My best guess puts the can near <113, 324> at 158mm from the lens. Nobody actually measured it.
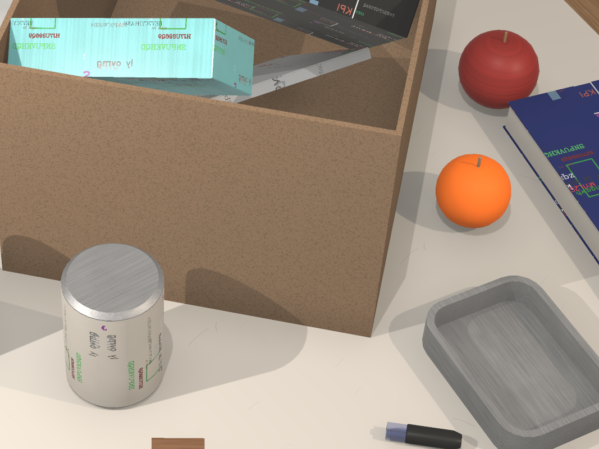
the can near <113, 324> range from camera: 1171mm.
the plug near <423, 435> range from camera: 1234mm.
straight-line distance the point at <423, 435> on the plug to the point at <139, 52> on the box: 351mm.
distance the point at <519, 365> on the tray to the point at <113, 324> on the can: 330mm.
